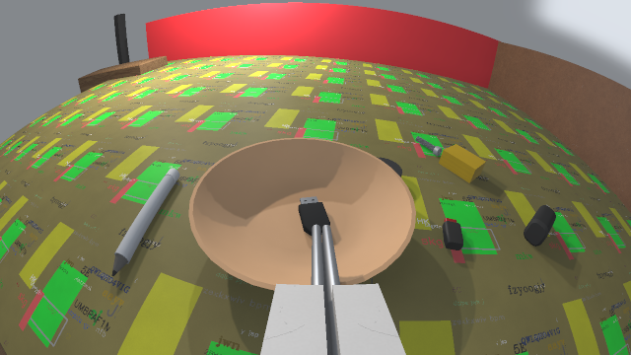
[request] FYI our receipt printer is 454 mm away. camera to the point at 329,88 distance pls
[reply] roughly 530 mm
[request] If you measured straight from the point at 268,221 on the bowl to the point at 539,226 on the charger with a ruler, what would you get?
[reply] roughly 248 mm
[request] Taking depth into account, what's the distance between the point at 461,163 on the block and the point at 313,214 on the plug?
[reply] roughly 193 mm
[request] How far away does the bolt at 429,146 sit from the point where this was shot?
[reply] roughly 304 mm
